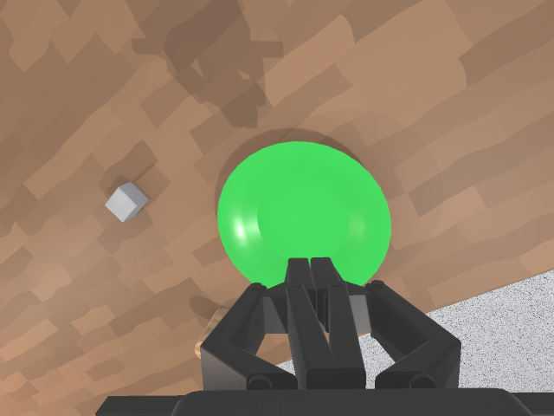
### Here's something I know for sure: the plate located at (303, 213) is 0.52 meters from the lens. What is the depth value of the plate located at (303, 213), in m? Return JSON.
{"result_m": 0.52}

